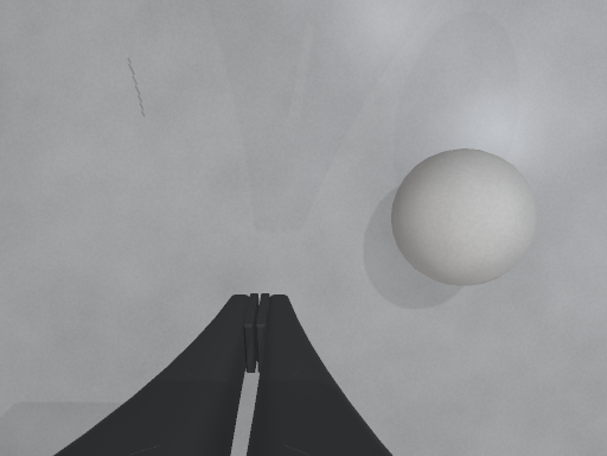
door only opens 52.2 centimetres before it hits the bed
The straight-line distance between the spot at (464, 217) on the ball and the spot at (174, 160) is 9.2 centimetres.
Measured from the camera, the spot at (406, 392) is 14.9 centimetres away.
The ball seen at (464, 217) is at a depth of 10.4 centimetres.
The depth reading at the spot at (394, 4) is 13.6 centimetres.
